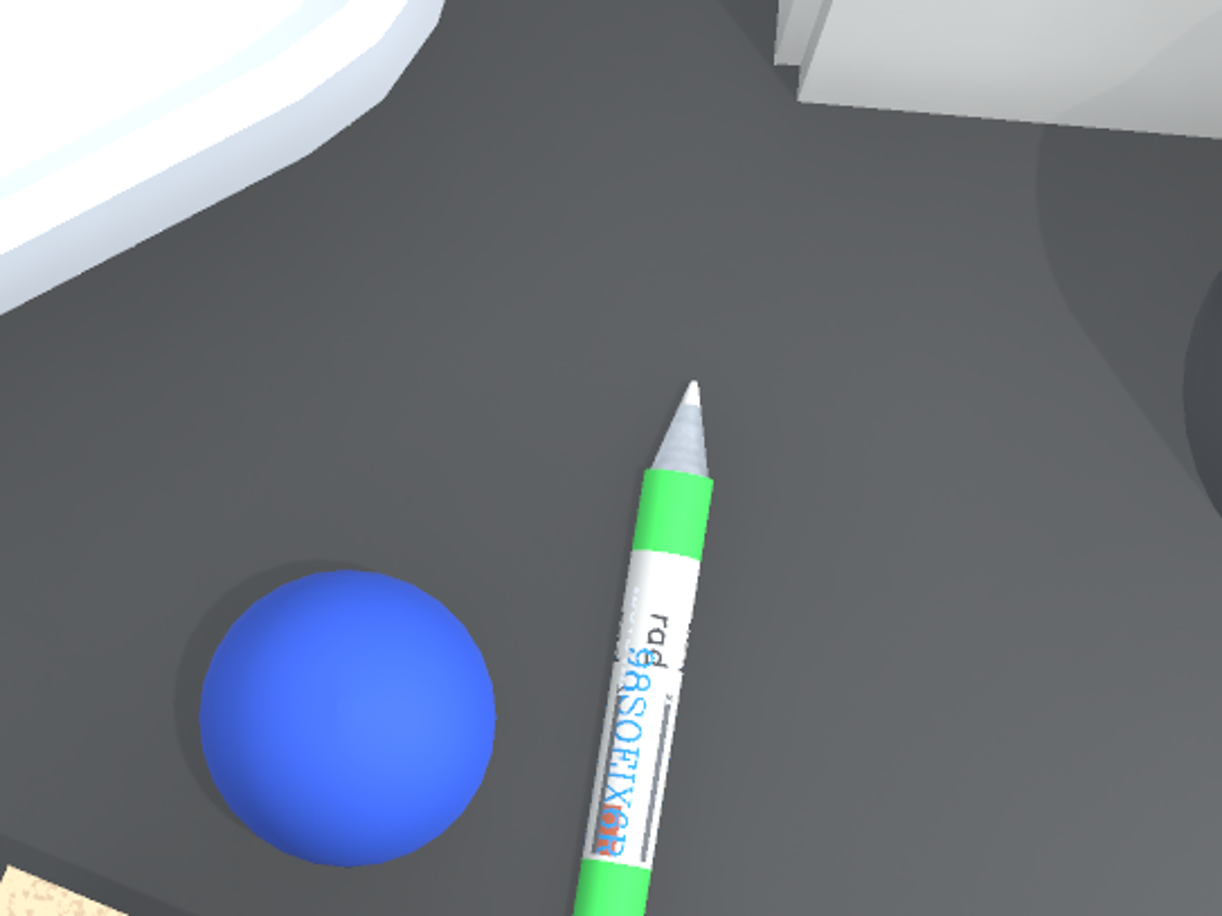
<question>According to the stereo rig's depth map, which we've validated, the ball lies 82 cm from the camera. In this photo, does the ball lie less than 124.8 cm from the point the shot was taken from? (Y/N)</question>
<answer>Y</answer>
